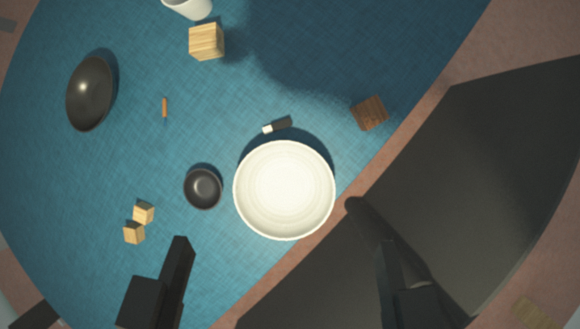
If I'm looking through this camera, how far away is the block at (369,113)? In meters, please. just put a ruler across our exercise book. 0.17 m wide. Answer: 0.38
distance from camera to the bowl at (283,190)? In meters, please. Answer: 0.441
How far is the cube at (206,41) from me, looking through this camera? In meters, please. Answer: 0.368
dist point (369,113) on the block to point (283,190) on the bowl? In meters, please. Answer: 0.197
